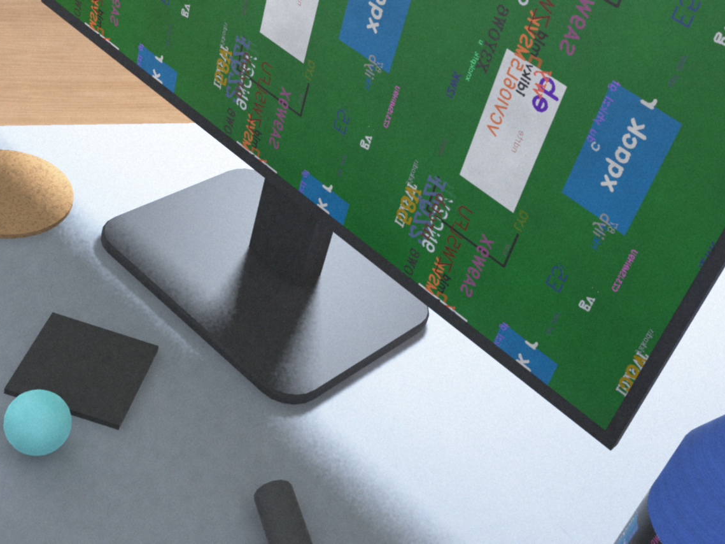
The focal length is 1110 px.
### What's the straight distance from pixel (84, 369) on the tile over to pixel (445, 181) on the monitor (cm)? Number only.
26.8

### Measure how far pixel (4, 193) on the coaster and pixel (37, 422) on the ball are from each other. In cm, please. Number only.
25.6

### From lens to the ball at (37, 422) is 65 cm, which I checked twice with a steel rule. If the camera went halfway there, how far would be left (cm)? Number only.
32.5

